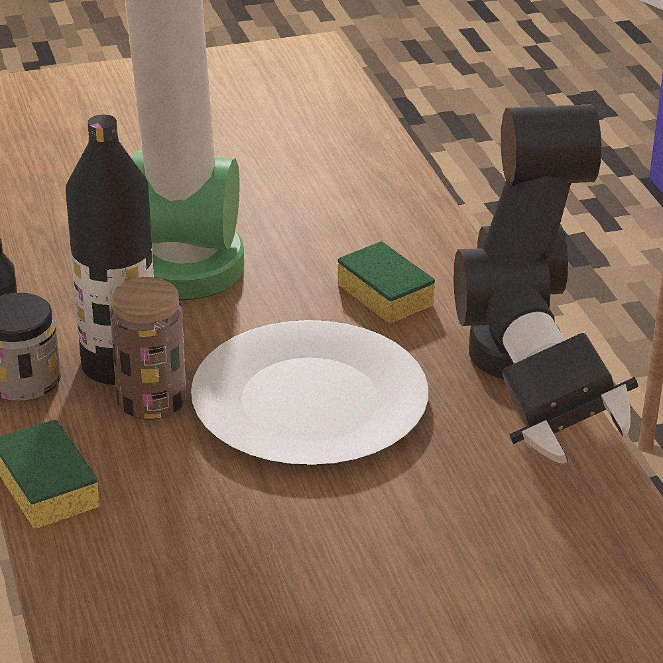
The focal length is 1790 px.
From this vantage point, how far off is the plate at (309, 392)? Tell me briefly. Roughly 6.5 ft from the viewpoint.
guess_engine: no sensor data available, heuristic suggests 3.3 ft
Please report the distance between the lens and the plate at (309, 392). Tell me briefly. Somewhere near 6.5 ft.
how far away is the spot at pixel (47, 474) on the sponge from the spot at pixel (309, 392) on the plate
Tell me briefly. ~1.1 ft
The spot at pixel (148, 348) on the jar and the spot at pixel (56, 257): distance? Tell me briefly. Just about 1.2 ft.
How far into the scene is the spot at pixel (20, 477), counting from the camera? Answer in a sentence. The camera is 5.9 ft from the spot at pixel (20, 477).
